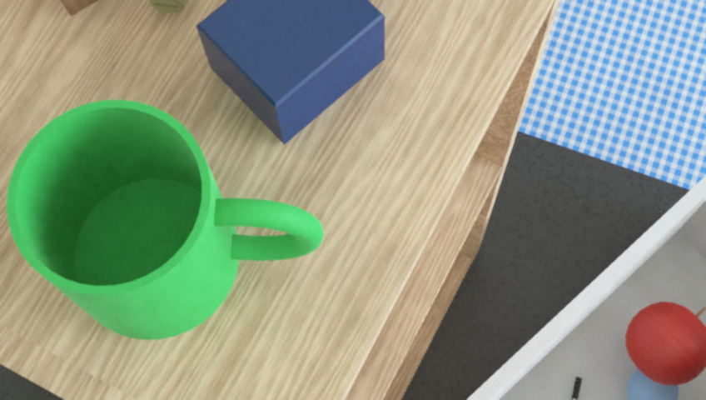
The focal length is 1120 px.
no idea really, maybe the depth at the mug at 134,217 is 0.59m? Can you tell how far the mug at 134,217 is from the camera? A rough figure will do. about 0.46m
